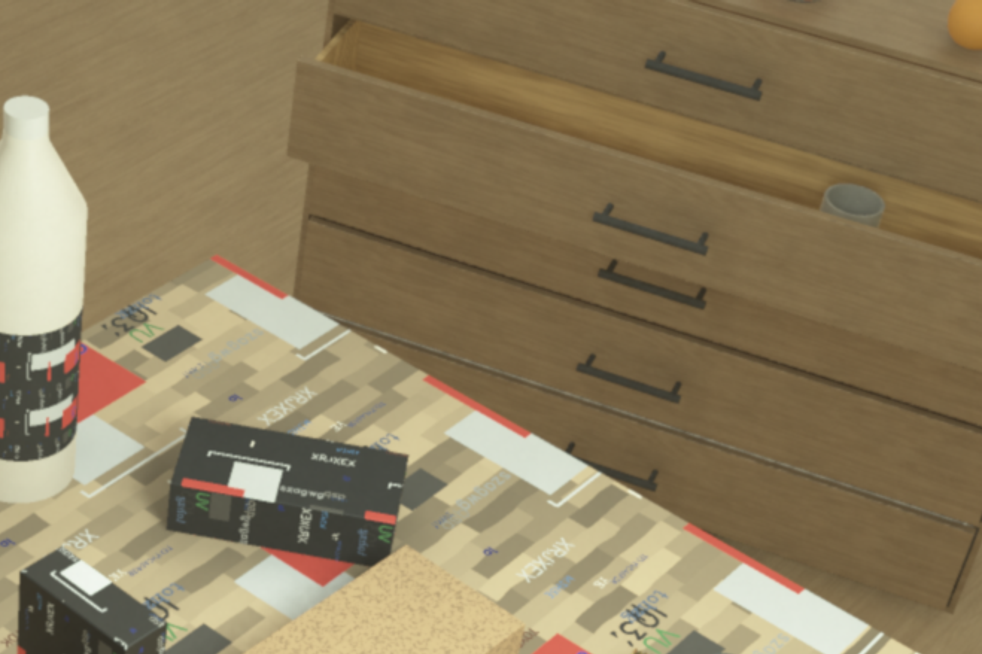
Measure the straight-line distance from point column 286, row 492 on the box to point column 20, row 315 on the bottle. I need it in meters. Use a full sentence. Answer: Taking depth into account, point column 286, row 492 on the box and point column 20, row 315 on the bottle are 0.24 m apart.
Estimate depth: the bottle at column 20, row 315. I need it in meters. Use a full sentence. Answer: The camera sees the bottle at column 20, row 315 at a depth of 1.62 m.
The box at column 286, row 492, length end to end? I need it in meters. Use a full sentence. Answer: The overall length of the box at column 286, row 492 works out to 0.17 m.
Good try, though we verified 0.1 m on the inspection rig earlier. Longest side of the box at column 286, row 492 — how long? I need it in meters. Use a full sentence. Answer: The span of the box at column 286, row 492 along its longest direction is 0.1 m.
